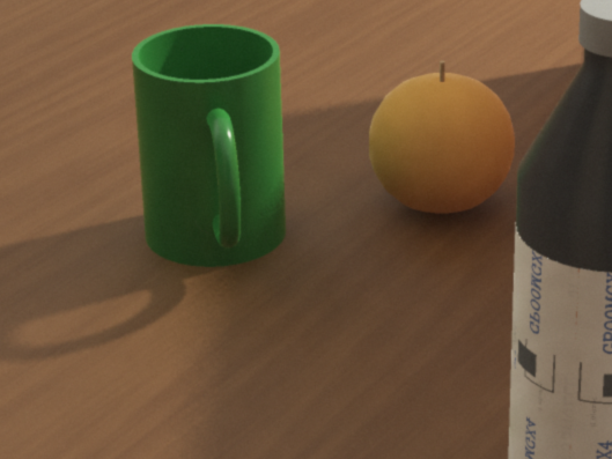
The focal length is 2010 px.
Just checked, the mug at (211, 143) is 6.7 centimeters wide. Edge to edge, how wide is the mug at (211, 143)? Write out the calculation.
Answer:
True size ≈ 6.7 cm (from the question)
No estimate is needed, so the answer is 6.7 cm.
